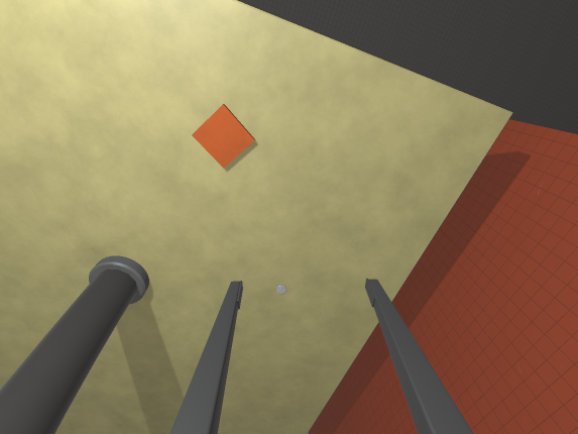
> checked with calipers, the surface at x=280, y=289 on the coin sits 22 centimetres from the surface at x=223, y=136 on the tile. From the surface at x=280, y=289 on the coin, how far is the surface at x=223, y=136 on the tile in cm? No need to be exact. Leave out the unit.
22
